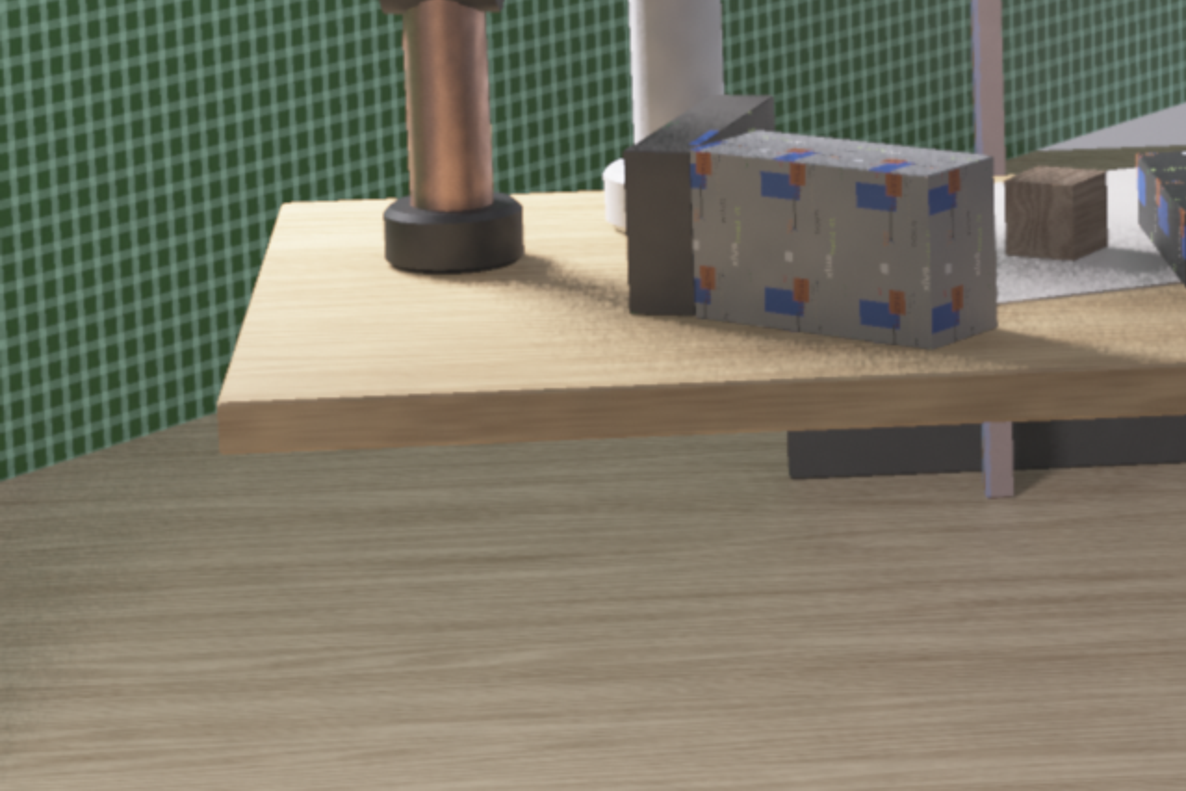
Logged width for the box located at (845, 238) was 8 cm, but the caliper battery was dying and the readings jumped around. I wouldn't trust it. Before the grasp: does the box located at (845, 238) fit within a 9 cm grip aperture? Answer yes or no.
No.
